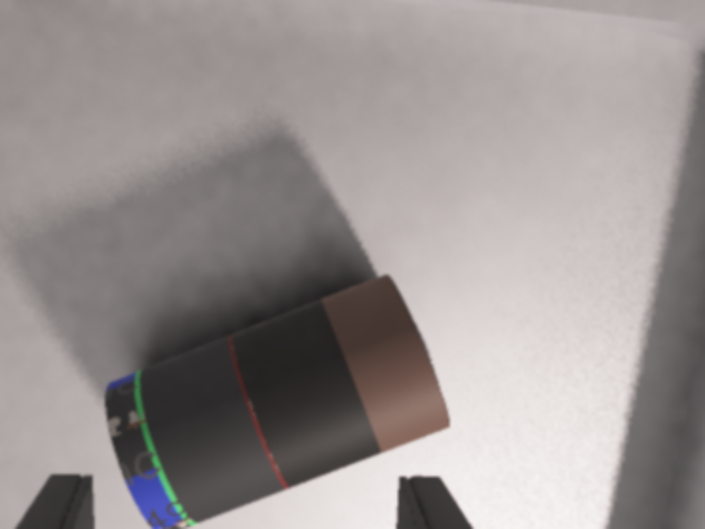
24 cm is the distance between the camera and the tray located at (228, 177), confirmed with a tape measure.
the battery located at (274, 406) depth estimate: 21 cm
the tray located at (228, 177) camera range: 24 cm
